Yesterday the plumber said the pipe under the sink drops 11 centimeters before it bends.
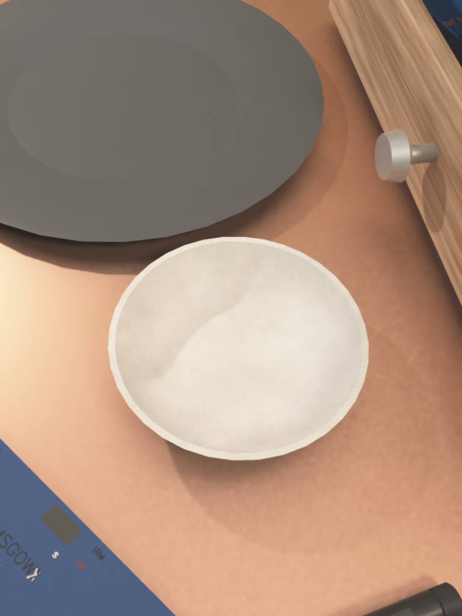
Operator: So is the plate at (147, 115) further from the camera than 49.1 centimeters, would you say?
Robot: no
